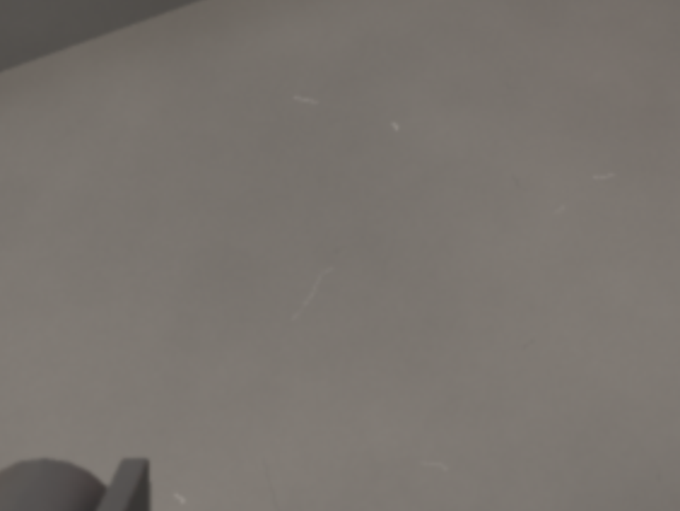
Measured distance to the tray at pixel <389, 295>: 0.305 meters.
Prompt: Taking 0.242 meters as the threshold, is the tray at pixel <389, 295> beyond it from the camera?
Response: yes

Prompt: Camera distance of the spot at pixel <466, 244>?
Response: In camera coordinates, the spot at pixel <466, 244> has a depth of 0.309 meters.

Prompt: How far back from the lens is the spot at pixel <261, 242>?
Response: Relative to the camera, the spot at pixel <261, 242> sits at a depth of 0.319 meters.

